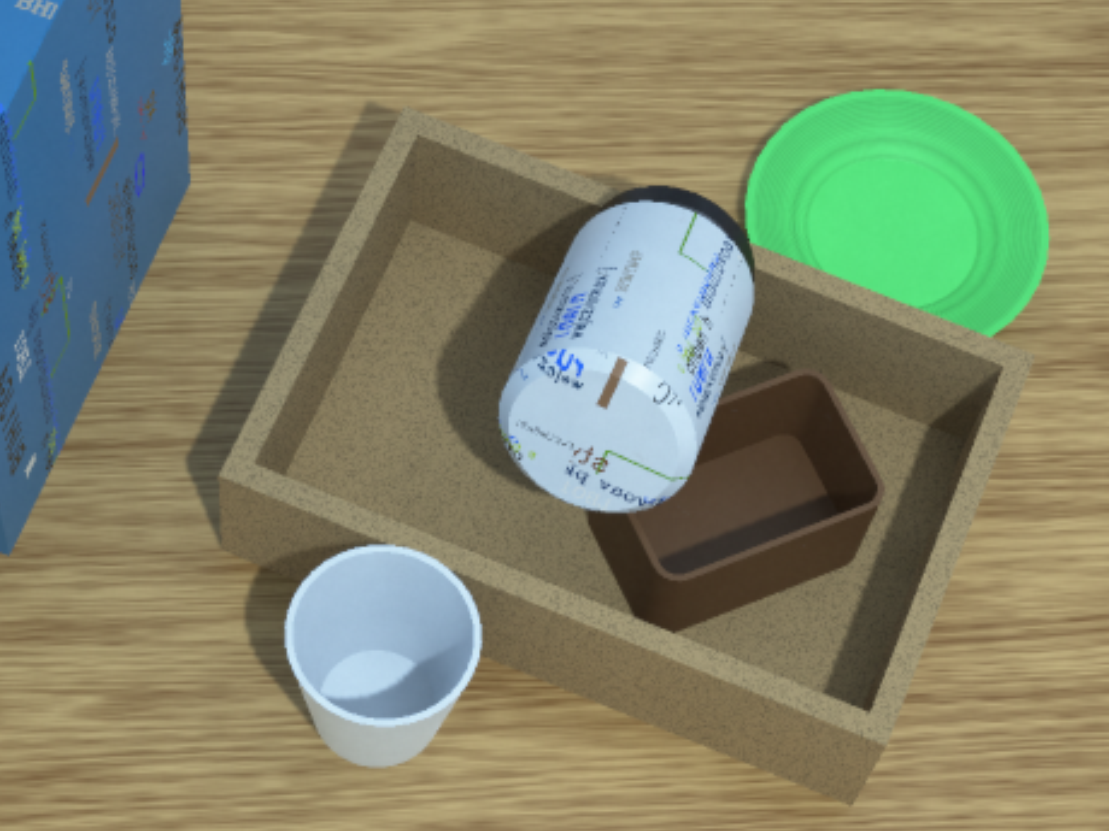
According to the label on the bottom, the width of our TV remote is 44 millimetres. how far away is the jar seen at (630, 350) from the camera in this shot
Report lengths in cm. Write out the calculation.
Physical size ≈ 8.1 cm
Edge pixels: (542, 306), (721, 389)
Apparent size = sqrt((721 - 542)^2 + (389 - 306)^2) = 197 px
Focal length ≈ 2800 px
Depth = focal length * physical size / apparent size = 2800 * 8.1 / 197 = 115.1 cm
